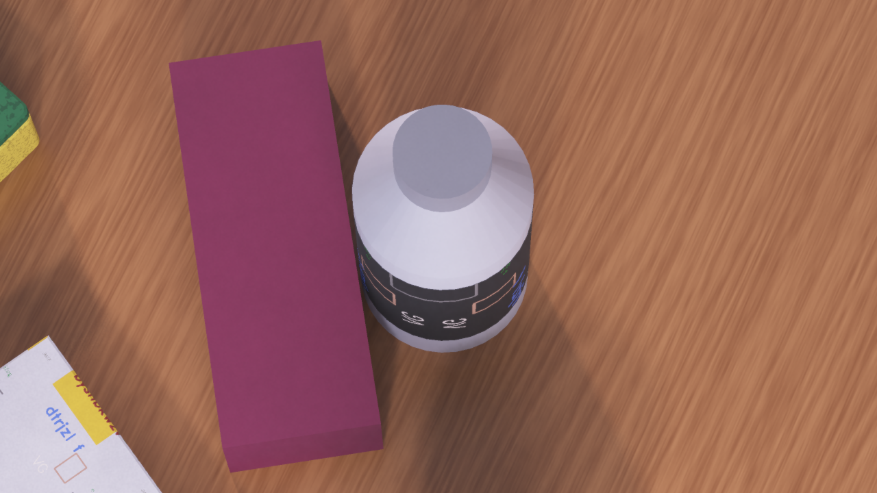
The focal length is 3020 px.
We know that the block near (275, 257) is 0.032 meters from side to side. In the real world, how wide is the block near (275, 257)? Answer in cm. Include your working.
Physical size = 3.2 cm (given)
There's nothing to calculate: the width is 3.2 cm.
